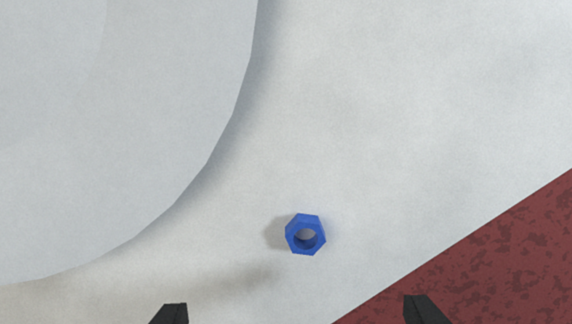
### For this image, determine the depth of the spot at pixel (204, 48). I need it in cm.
16.2cm.

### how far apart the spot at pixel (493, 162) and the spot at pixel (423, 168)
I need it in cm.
3.1cm.

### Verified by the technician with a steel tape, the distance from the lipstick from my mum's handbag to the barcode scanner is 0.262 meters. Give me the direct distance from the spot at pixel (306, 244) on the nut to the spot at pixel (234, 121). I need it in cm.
6.4cm.

